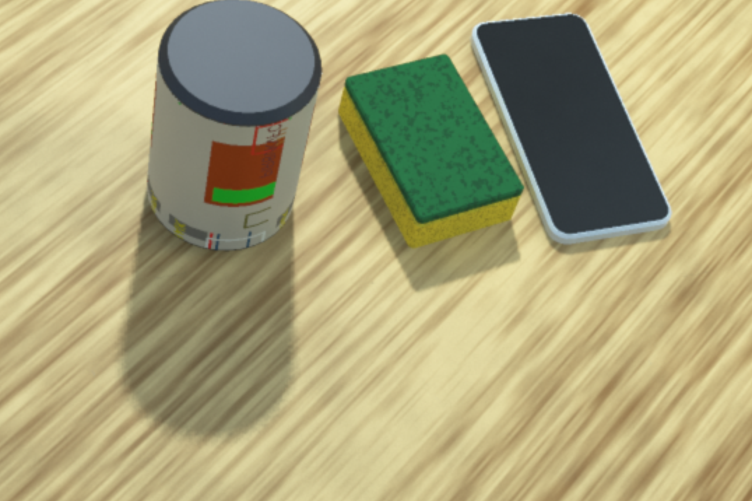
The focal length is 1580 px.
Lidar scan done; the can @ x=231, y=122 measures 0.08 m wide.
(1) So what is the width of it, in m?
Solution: 0.08 m
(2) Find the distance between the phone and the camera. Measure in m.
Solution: 0.982 m
